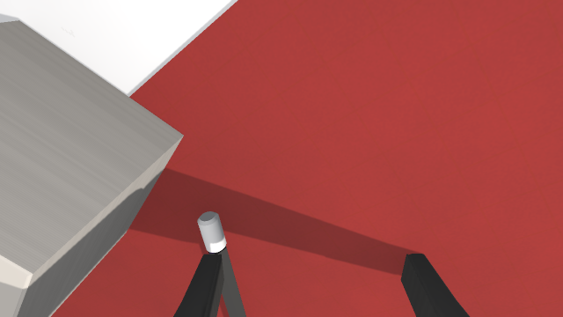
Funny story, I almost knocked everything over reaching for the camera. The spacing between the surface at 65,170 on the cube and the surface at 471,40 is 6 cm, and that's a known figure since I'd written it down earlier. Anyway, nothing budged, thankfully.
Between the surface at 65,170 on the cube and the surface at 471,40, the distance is 6 cm.
